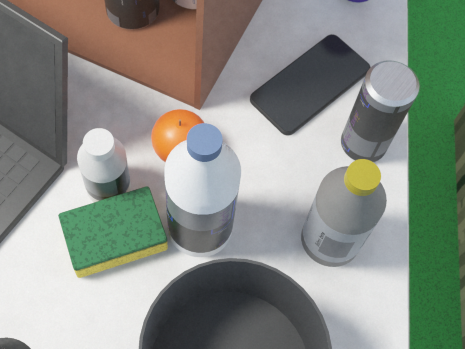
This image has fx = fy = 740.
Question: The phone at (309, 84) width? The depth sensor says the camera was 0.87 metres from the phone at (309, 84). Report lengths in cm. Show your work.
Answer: Distance from the camera ≈ 87.0 cm (your figure)
Opposite edges: (292, 62), (327, 105)
Apparent size = √((327 − 292)² + (105 − 62)²) = 55 px
Real size = distance from the camera × apparent size / focal length = 87.0 × 55 / 740 = 6.5 cm
